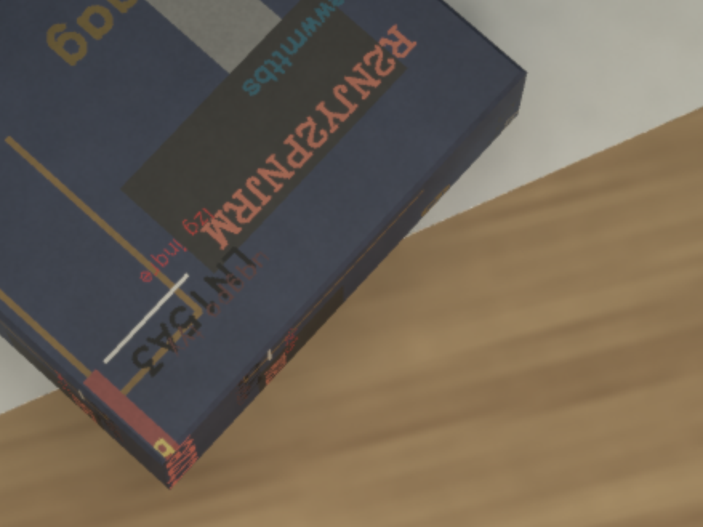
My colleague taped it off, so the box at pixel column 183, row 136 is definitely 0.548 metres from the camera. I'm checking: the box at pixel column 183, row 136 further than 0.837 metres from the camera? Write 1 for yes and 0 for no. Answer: 0
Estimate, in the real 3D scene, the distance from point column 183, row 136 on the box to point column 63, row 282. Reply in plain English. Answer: It comes to 0.035 metres.
